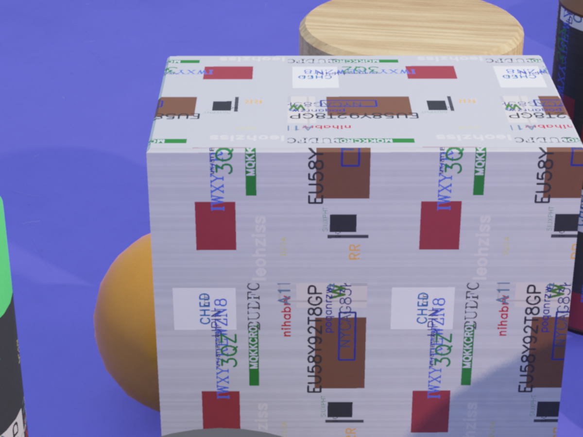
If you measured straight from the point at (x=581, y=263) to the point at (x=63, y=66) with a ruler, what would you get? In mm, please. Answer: 392
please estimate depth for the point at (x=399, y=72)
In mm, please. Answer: 358
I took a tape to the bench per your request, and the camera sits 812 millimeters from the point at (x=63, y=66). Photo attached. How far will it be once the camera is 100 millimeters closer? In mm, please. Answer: 712
